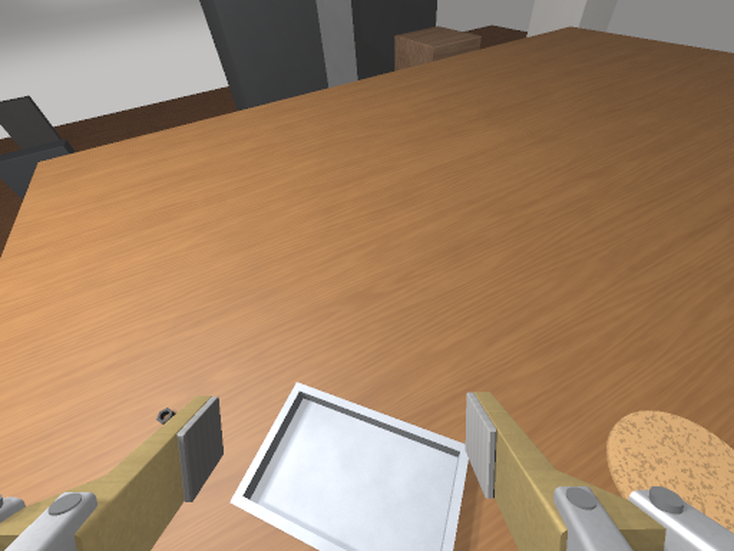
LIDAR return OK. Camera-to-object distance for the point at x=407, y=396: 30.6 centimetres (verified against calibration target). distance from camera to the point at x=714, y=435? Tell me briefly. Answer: 26.2 centimetres.
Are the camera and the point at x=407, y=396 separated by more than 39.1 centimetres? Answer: no
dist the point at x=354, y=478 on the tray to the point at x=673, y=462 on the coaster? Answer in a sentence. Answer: It comes to 24.5 centimetres.
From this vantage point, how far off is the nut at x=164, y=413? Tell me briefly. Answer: 30.9 centimetres from the camera.
